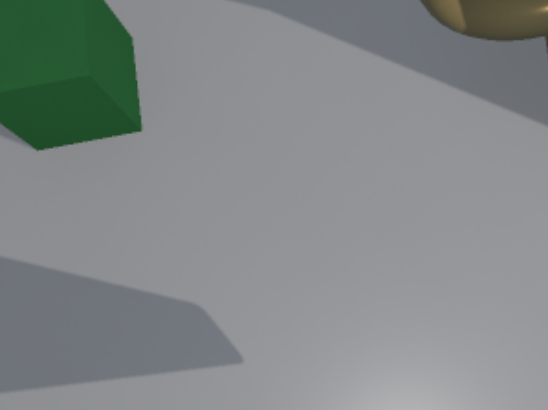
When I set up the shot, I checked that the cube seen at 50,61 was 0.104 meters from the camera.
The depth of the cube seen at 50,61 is 0.104 meters.
